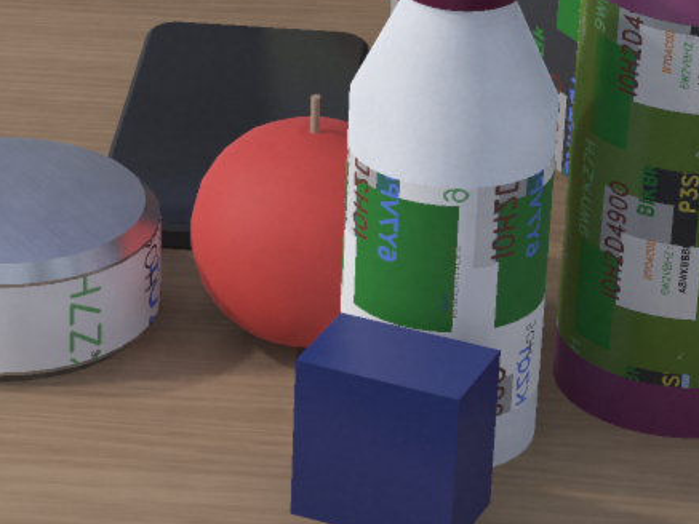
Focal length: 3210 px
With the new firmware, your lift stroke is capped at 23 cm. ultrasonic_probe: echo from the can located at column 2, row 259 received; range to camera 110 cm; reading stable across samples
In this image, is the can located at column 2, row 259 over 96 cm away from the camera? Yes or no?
Yes
